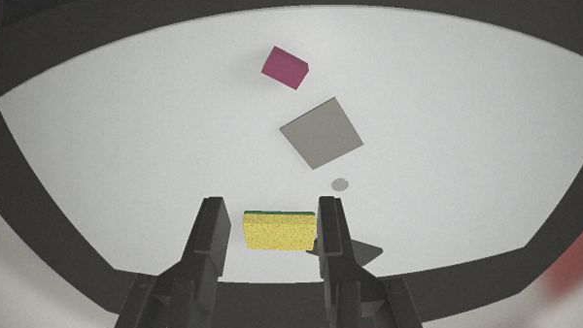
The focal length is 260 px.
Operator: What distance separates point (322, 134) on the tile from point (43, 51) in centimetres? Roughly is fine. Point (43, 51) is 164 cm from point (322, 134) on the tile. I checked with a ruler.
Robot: In the real scene, point (322, 134) on the tile and point (43, 51) are separated by 164 cm, point to point.
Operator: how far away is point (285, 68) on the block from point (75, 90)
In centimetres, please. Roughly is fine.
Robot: The 3D distance between point (285, 68) on the block and point (75, 90) comes to 30 cm.
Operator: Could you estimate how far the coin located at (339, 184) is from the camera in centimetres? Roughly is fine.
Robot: Relative to the camera, the coin located at (339, 184) sits at a depth of 37 cm.
